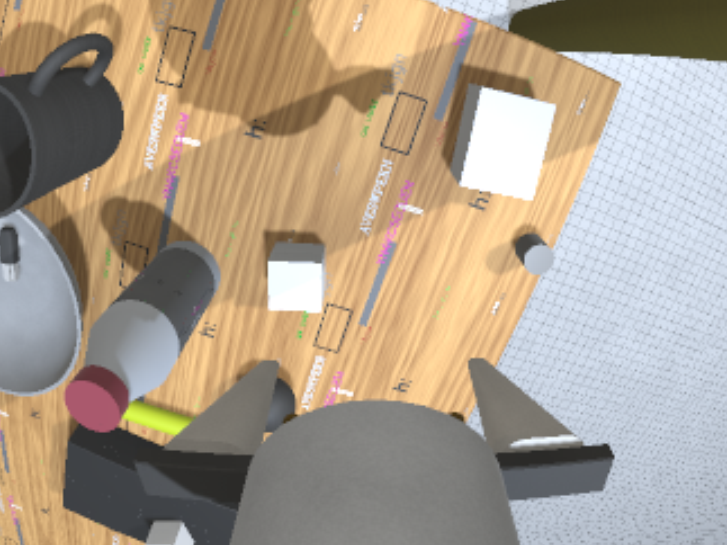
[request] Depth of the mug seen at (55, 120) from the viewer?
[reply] It's roughly 23.8 cm from the lens.
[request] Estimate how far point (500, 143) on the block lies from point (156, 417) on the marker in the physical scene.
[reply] They're about 32.9 cm apart.
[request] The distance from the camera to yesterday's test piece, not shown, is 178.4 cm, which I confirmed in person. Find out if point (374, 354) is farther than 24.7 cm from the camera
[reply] Yes.
